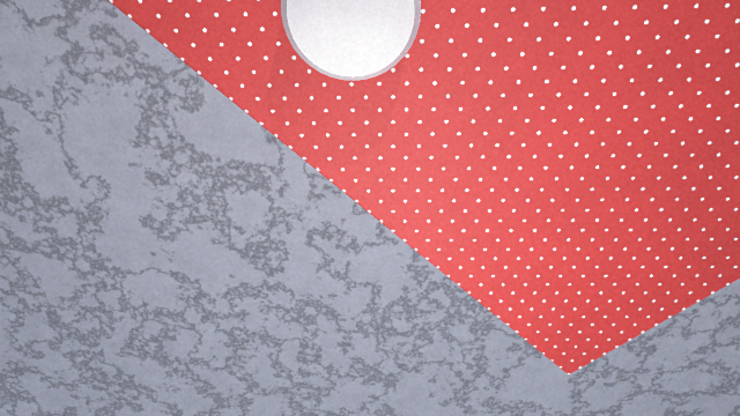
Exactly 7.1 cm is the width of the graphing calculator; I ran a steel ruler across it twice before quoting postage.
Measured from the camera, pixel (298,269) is 153 cm away.
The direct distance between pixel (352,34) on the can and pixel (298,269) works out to 125.4 cm.
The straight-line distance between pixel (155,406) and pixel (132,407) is 8.5 cm.
